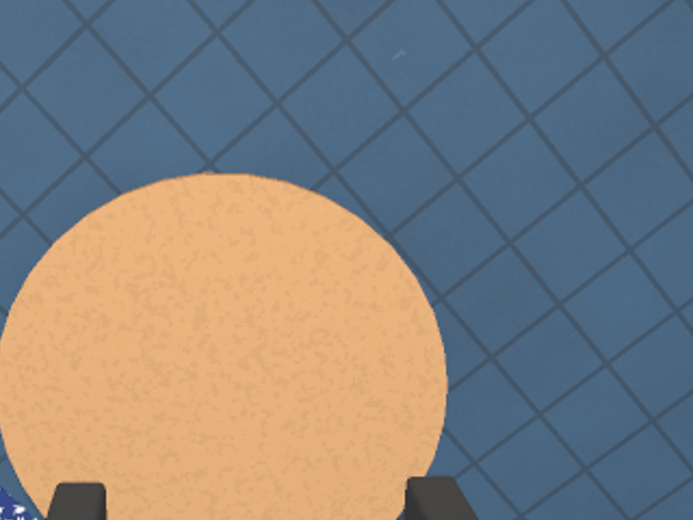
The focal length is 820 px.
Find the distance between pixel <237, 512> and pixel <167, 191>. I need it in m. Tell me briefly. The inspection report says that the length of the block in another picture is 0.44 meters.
The distance from pixel <237, 512> to pixel <167, 191> is 0.075 meters.
